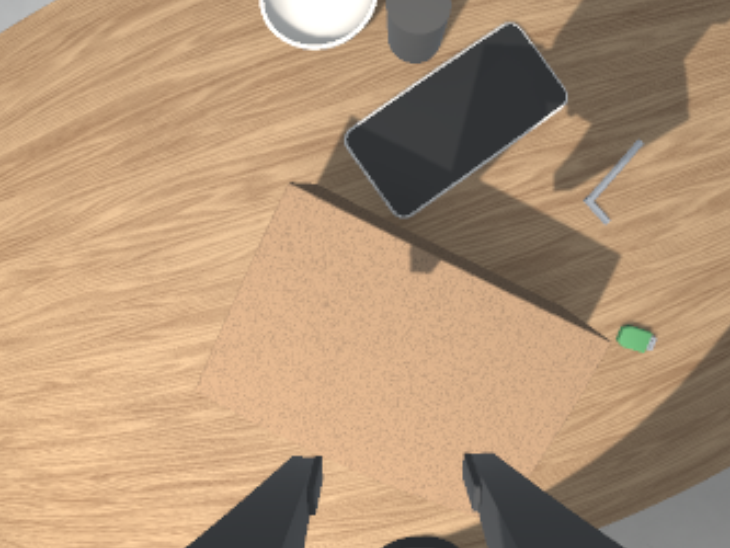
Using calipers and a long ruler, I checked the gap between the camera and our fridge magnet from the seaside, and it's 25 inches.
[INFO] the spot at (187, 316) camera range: 15.1 inches
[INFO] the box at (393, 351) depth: 10.9 inches
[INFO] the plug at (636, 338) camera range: 14 inches
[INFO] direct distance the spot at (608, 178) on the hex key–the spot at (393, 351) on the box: 8.2 inches
